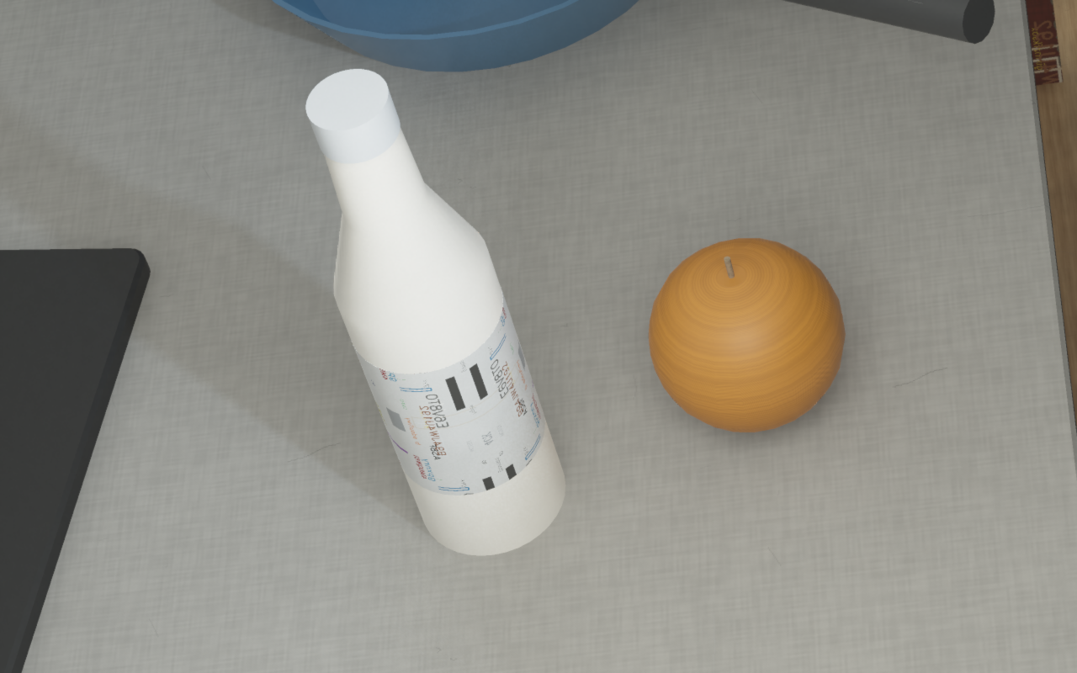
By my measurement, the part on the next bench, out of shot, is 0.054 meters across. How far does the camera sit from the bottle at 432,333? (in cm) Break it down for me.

Actual size: about 5.9 cm
Edge pixels: (350, 337), (499, 284)
Size in pixels = sqrt((499 - 350)^2 + (337 - 284)^2) = 158 px
Focal length: about 3200 px
Distance = focal length * actual size / size in pixels = 3200 * 5.9 / 158 = 119.5 cm
